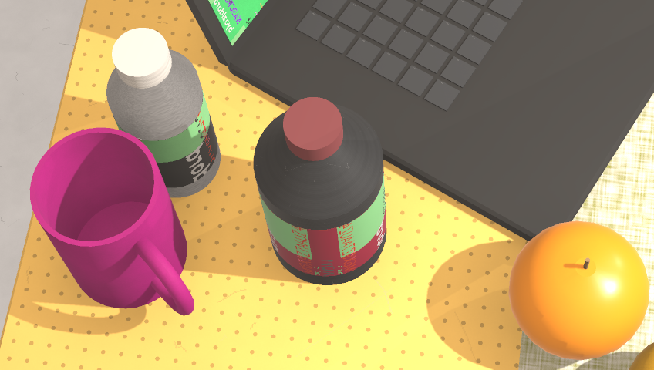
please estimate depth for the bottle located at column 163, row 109 75 centimeters from the camera.
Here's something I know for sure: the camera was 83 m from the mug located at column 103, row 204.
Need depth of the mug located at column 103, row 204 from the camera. I think there's been a mix-up: it looks like 83 centimeters, not 83 m.
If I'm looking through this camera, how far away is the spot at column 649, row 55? About 84.7 centimeters from the camera.
